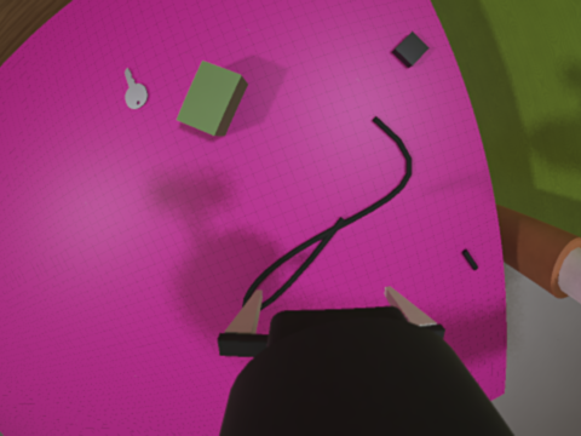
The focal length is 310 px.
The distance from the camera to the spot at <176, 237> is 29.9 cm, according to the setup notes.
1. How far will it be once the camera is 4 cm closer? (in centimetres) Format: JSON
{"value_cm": 25.9}
